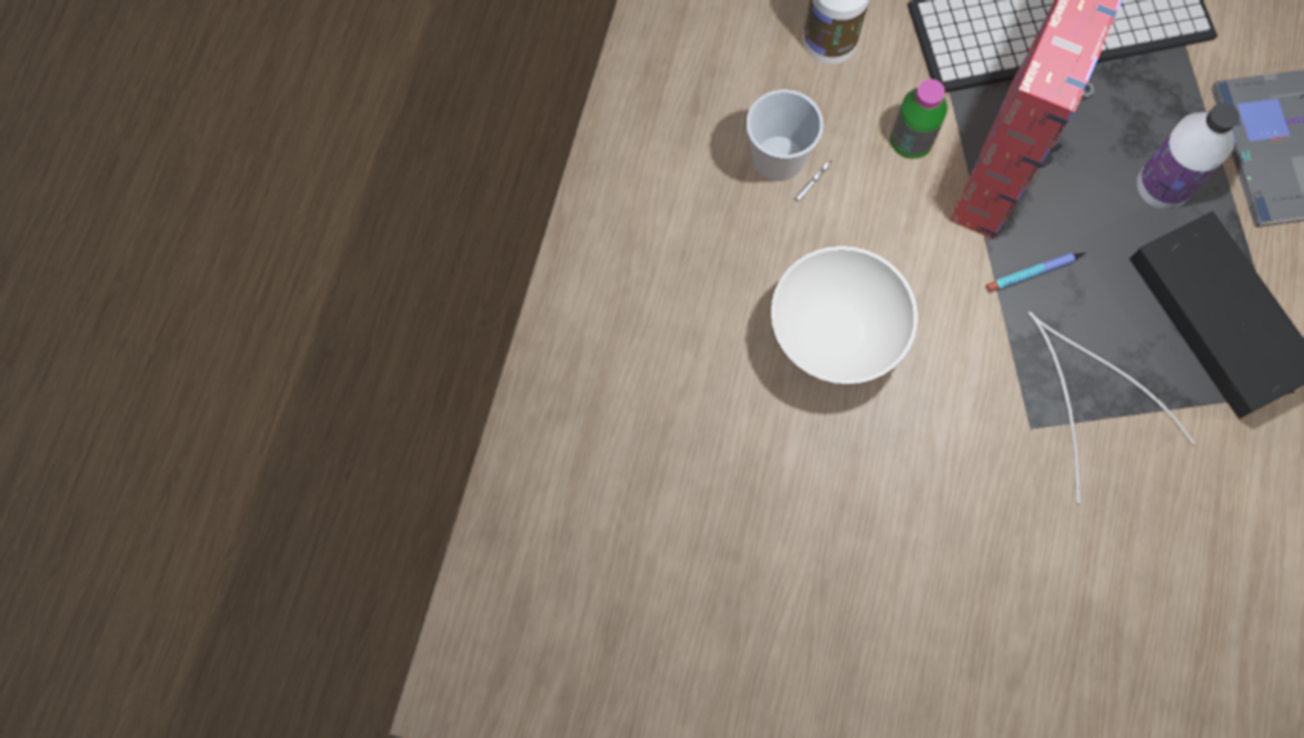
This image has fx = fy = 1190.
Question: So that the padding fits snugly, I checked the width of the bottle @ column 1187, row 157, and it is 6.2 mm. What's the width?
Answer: That 6.2 mm doesn't fit this picture. I'd estimate 6.2 cm.

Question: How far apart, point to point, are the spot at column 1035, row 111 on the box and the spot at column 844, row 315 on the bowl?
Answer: It's about 32.9 cm.

